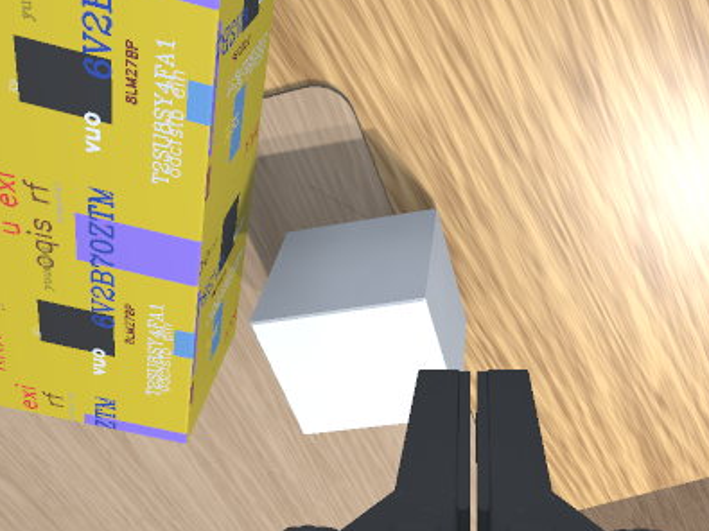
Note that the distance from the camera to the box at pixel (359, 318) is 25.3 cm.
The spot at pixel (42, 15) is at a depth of 19.9 cm.
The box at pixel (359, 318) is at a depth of 25.3 cm.
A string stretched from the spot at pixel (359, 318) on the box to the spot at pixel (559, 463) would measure 17.9 cm.
